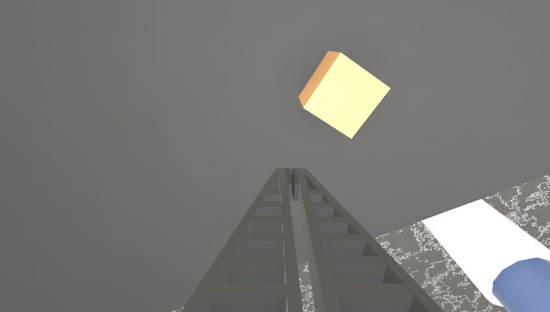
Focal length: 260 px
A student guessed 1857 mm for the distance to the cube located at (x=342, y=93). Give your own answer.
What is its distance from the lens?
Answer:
Approx. 199 mm
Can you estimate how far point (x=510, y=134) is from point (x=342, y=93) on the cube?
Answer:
Approx. 192 mm
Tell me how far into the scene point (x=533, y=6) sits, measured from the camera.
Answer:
Approx. 218 mm
